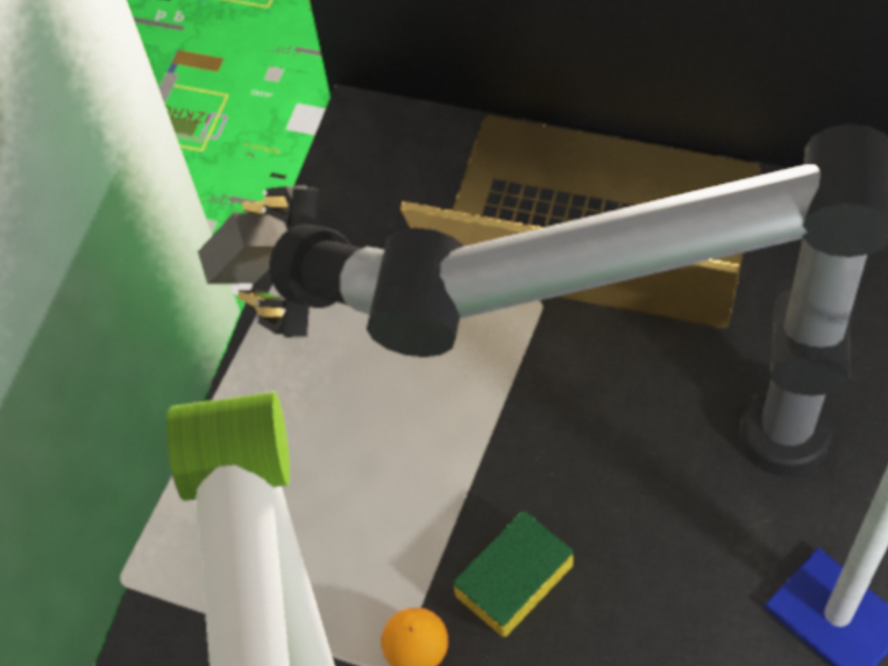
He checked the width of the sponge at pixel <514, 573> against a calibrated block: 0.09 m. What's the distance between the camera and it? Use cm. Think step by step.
Actual span = 9.0 cm (as stated)
Edges: (487, 548), (541, 598)
Apparent span = sqrt((541 - 487)**2 + (598 - 548)**2) = 74 px
Focal length ~ 1450 px
Depth = focal length * actual span / apparent span = 1450 * 9.0 / 74 = 176.4 cm
